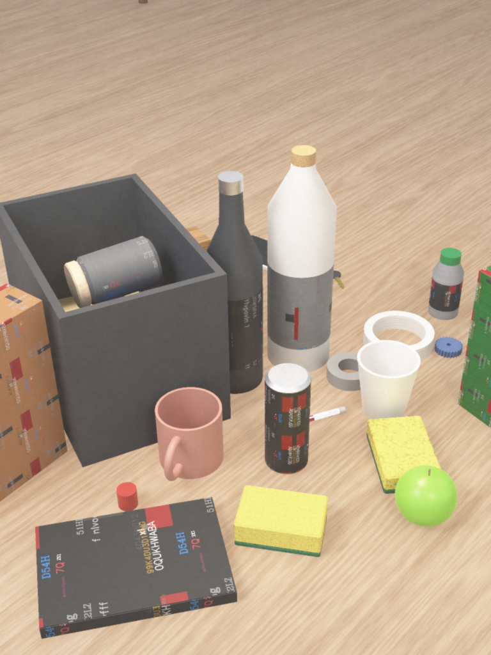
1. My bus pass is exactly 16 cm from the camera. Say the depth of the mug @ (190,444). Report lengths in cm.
106
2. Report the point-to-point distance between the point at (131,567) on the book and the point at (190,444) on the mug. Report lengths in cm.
16
